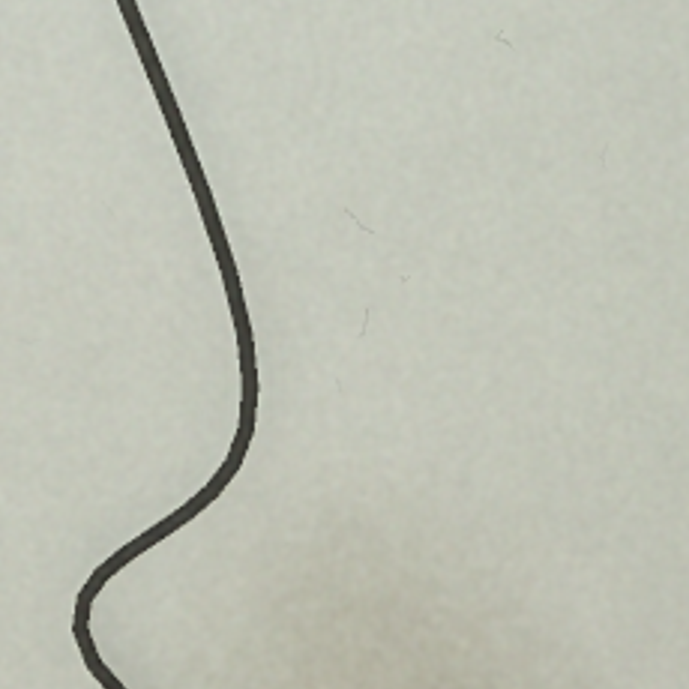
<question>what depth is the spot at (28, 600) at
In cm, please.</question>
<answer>39.2</answer>
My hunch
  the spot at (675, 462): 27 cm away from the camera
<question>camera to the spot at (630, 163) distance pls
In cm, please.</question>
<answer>37.6</answer>
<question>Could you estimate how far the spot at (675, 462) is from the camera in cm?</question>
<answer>40.5</answer>
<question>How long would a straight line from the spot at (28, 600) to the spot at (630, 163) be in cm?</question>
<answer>22.8</answer>
